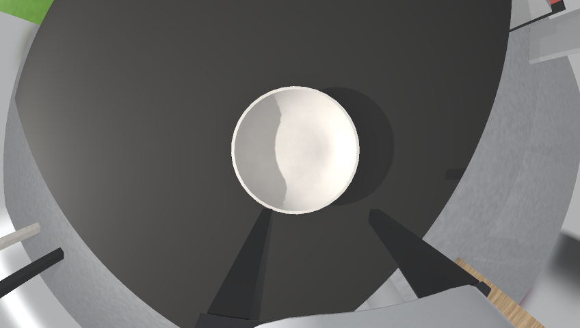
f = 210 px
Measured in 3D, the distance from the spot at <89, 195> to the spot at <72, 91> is 0.191 m.
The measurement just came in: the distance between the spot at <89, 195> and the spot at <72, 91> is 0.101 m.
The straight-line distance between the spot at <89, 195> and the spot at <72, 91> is 0.101 m.
